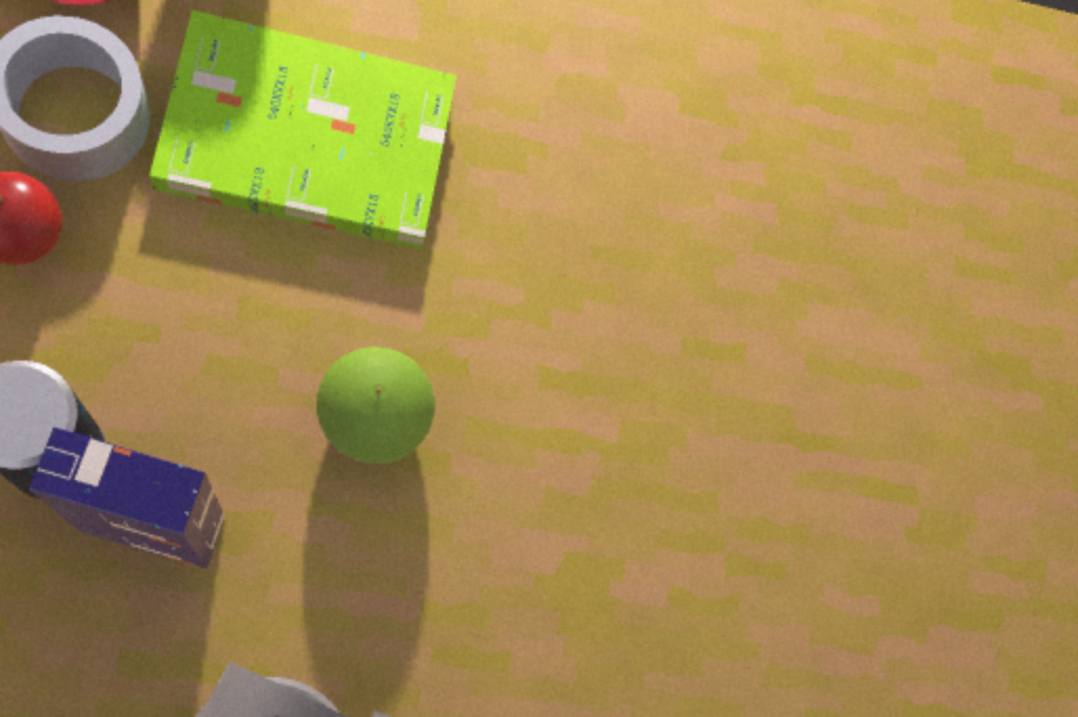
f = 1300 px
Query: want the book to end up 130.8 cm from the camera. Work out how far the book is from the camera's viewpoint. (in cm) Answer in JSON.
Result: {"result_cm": 95}
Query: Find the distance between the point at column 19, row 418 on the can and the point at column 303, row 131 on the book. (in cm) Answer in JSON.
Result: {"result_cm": 30.5}
